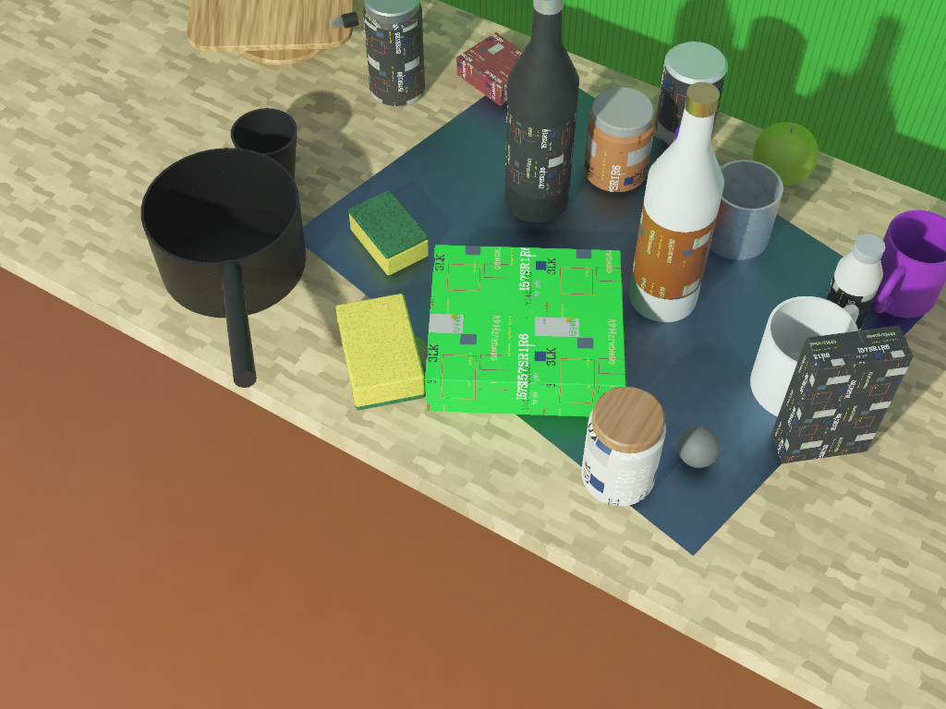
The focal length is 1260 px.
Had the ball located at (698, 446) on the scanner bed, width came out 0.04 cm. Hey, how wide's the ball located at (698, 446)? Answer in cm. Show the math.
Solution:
0.04 cm can't be right, so I'll go by the picture.
Distance from the camera ≈ 125.5 cm
Edge pixels: (677, 446), (720, 446)
Size in pixels = 720 - 677 = 43 px
Real size = distance from the camera × size in pixels / focal length = 125.5 × 43 / 1260 = 4.3 cm
